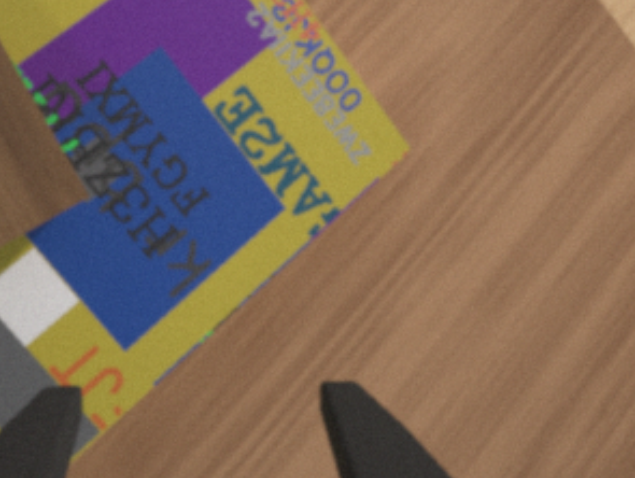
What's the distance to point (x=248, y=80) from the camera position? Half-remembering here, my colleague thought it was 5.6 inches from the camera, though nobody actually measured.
6.6 inches
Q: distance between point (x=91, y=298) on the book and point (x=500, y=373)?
5.6 inches
